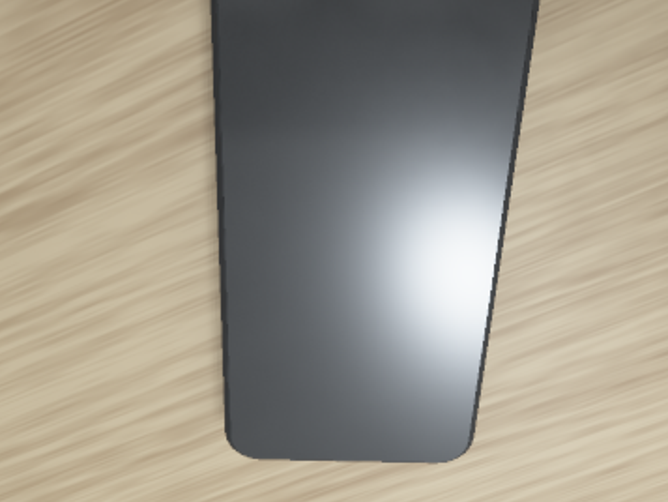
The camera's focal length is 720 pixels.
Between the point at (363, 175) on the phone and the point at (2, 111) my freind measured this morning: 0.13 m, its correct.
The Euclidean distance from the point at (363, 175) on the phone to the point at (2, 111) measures 0.13 m.
